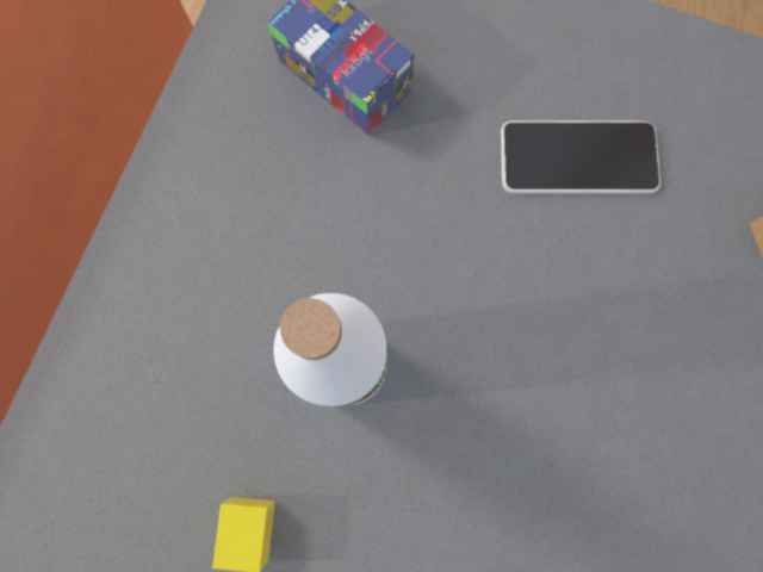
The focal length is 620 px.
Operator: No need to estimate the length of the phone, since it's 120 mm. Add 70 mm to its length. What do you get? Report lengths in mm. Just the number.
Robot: 190
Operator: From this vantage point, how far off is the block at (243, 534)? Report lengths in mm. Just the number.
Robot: 408
